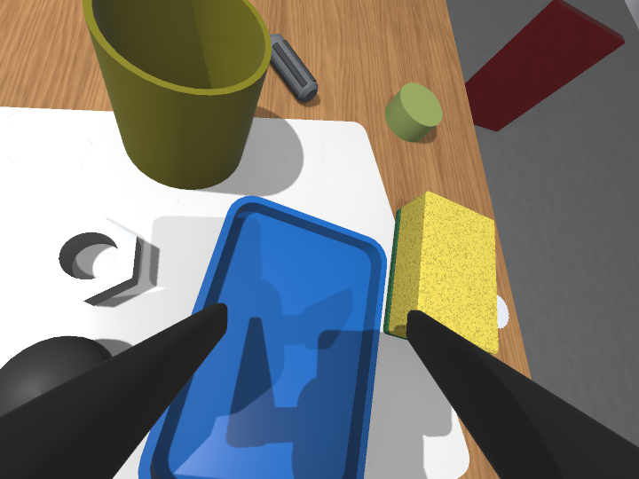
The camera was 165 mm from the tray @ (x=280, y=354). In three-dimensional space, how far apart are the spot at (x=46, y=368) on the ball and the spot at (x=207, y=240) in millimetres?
85 mm
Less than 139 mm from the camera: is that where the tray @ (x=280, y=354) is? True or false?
False
